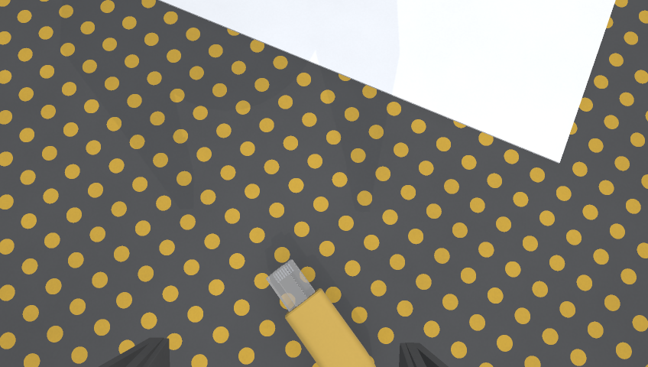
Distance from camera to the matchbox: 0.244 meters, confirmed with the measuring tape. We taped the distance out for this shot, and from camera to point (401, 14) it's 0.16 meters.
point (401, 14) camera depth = 0.16 meters.
